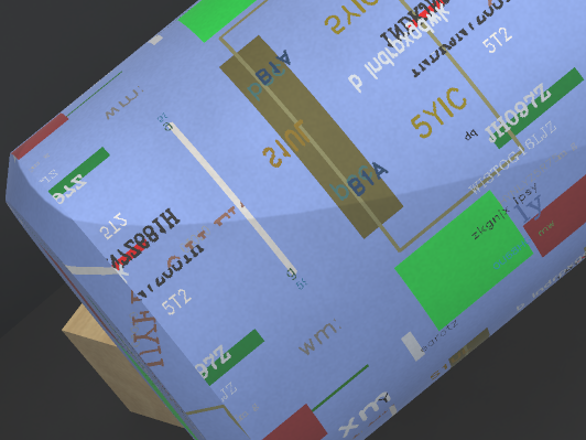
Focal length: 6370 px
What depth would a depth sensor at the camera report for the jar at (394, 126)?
112 cm
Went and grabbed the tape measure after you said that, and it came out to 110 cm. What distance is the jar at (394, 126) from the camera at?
110 cm
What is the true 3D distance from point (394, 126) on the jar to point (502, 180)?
2.2 cm
